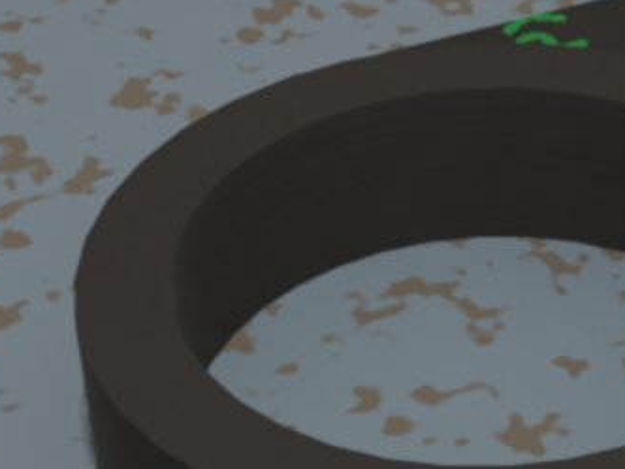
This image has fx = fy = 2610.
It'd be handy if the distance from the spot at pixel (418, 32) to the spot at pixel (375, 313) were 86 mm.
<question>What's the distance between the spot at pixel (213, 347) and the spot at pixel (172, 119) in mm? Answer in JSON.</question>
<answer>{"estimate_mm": 58}</answer>
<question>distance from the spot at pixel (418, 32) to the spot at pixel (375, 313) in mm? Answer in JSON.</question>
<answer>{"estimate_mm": 71}</answer>
